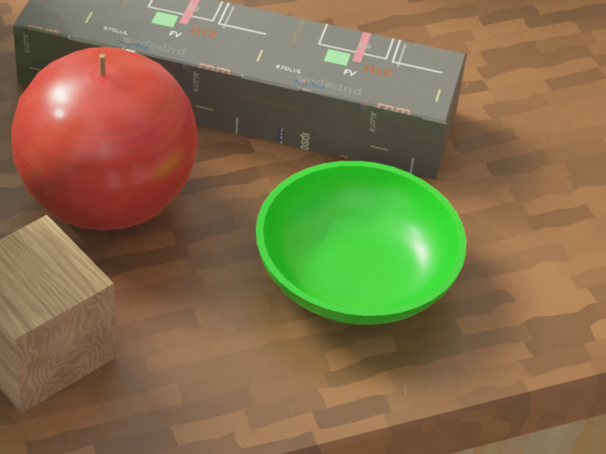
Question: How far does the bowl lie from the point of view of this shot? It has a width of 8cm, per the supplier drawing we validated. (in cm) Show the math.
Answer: Physical size = 8.0 cm (your figure)
Edges: (257, 242), (465, 242)
Size in pixels = 465 − 257 = 208 px
Focal length ≈ 1560 px
Depth = focal length × physical size ÷ size in pixels = 1560 × 8.0 ÷ 208 = 60.0 cm
